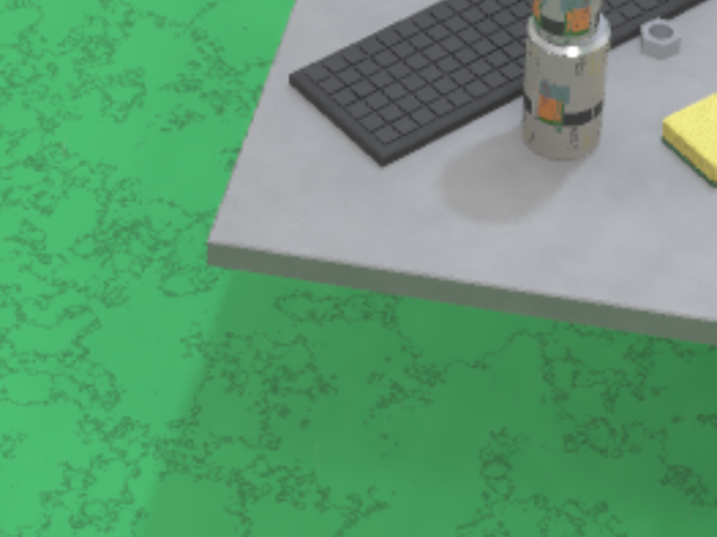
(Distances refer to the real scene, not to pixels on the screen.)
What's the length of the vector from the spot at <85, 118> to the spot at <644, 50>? approx. 104 cm
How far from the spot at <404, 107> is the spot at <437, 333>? approx. 74 cm
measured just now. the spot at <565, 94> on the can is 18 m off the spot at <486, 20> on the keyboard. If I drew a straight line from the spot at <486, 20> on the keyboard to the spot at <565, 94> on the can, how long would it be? 18 m can't be right. It looks like about 18 cm.
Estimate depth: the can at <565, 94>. approx. 211 cm
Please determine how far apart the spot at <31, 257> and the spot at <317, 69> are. approx. 84 cm
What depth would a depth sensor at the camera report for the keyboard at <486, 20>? approx. 227 cm
